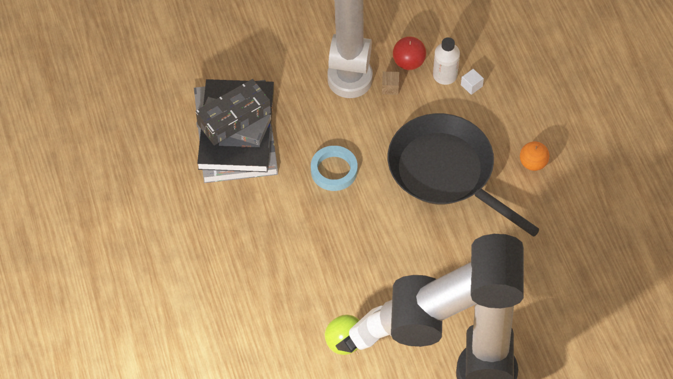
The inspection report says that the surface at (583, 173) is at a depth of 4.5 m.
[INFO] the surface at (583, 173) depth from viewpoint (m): 4.5
